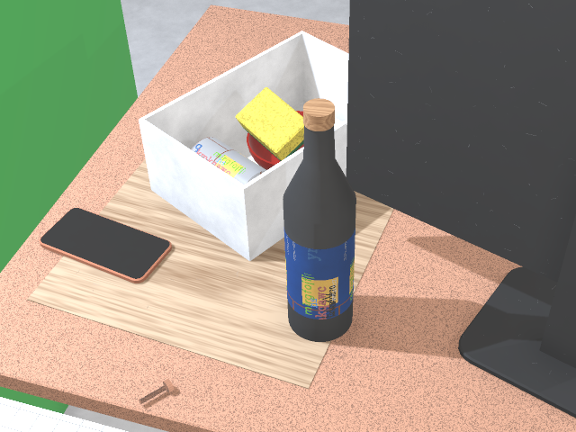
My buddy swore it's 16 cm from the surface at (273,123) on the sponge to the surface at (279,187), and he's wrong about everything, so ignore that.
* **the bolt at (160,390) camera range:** 93.4 cm
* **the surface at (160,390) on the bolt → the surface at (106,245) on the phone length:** 24.4 cm
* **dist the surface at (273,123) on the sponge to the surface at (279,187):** 13.4 cm
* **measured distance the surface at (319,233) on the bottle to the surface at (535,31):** 28.3 cm
